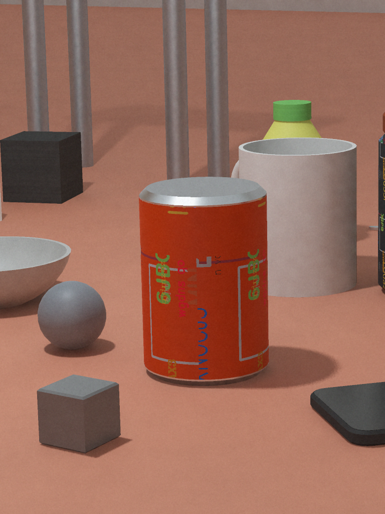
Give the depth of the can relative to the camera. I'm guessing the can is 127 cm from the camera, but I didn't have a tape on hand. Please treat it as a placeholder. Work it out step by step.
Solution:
Real span ≈ 12.6 cm
Endpoints: (202, 176), (207, 385)
Apparent span = sqrt((207 - 202)^2 + (385 - 176)^2) = 209 px
Focal length ≈ 1530 px
Distance from the camera = focal length * real span / apparent span = 1530 * 12.6 / 209 = 92.2 cm
